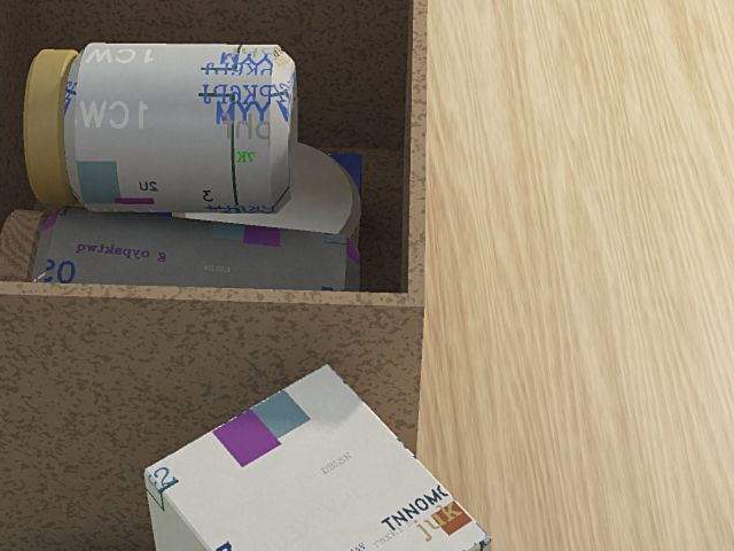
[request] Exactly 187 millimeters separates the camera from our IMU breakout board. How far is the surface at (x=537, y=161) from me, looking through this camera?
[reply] 875 millimeters
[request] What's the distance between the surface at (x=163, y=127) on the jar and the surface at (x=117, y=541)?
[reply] 159 millimeters
